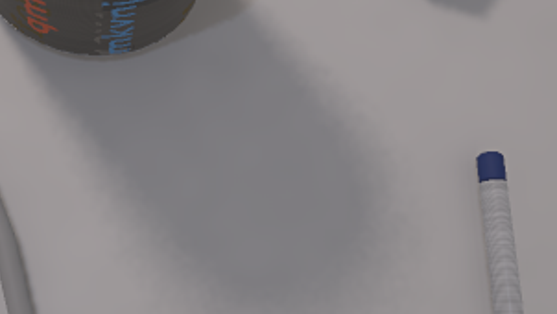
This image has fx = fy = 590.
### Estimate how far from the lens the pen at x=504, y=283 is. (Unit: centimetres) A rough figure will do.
about 20cm

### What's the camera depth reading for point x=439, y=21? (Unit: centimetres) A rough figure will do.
about 24cm

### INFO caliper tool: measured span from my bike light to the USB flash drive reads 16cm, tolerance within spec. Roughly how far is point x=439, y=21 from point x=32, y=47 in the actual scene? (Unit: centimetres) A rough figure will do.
about 15cm

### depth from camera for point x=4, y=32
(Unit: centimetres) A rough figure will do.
about 18cm

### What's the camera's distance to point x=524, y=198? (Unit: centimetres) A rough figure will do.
about 22cm

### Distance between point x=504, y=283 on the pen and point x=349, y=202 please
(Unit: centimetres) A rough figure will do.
about 6cm

